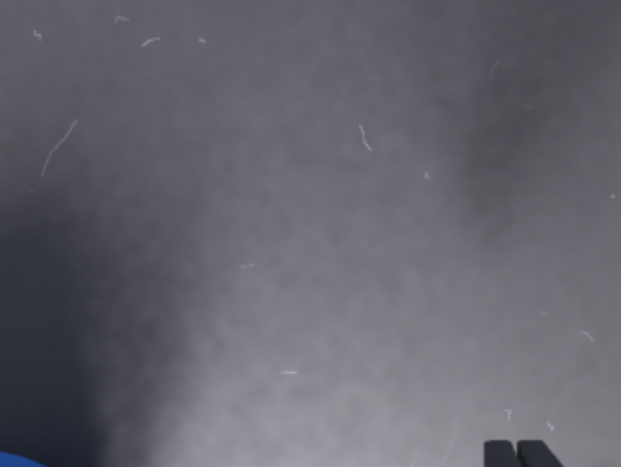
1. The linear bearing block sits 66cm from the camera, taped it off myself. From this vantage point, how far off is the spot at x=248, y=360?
roughly 20.6cm
